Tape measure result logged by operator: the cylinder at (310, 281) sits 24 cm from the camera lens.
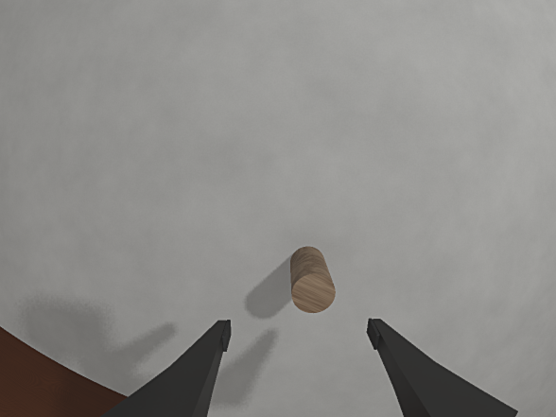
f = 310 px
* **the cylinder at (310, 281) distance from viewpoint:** 24 cm.
